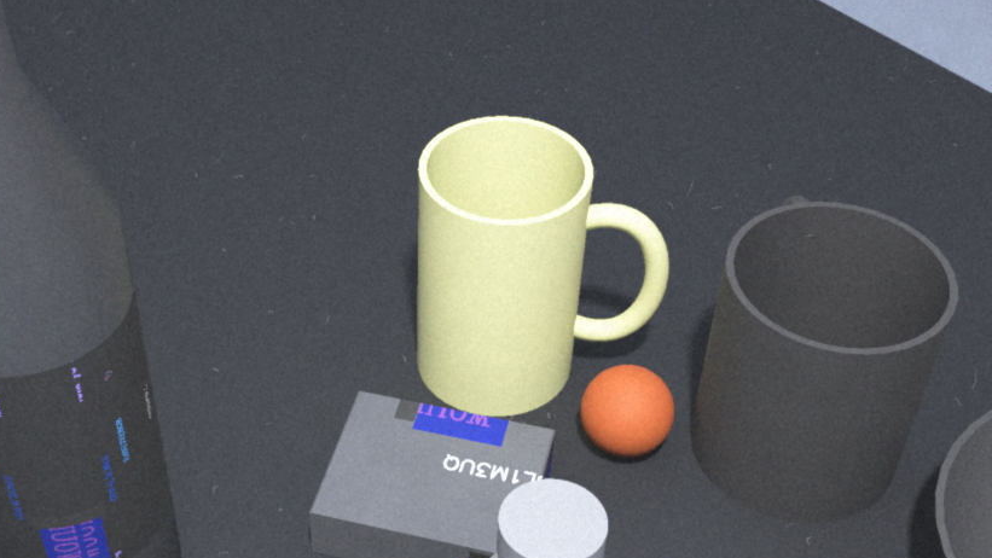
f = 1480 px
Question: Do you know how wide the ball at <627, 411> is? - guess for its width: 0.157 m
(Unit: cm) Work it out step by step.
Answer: Distance ≈ 62.3 cm
Endpoints: (595, 378), (660, 444)
Apparent span = √((660 - 595)² + (444 - 378)²) = 93 px
Real span = distance · apparent span / focal length = 62.3 · 93 / 1480 = 3.9 cm
